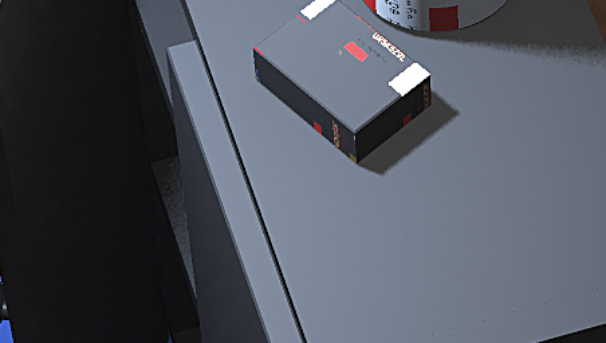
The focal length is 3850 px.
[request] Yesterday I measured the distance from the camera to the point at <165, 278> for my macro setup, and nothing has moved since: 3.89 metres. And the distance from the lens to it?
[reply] 3.89 metres
